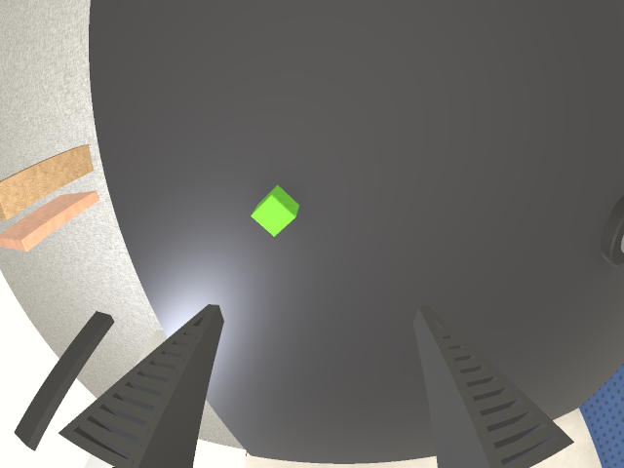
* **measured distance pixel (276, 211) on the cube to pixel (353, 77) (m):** 0.098
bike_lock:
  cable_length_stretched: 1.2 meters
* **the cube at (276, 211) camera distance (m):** 0.168
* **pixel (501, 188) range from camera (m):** 0.167
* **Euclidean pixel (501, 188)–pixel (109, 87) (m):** 0.318
